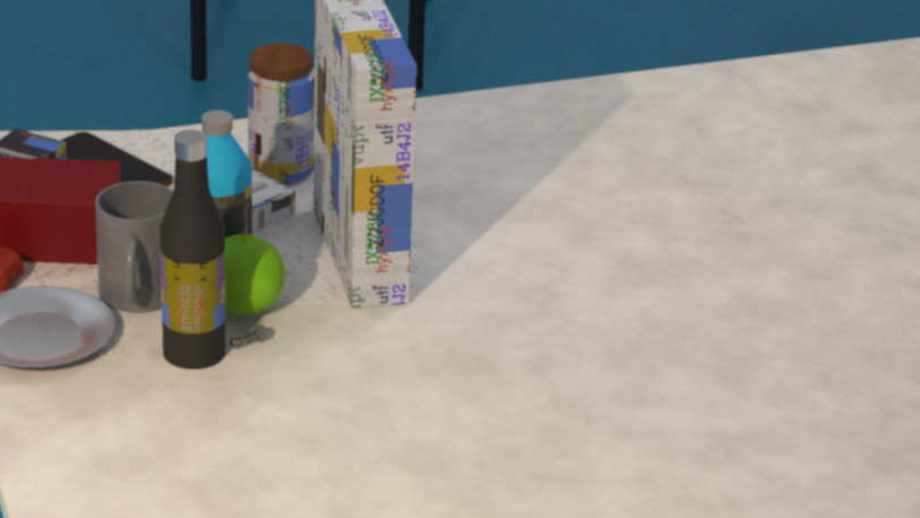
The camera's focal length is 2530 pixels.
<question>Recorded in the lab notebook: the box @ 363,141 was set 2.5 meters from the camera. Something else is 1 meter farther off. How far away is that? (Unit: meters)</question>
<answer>3.5 meters</answer>
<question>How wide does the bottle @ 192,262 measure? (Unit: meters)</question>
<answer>0.06 meters</answer>
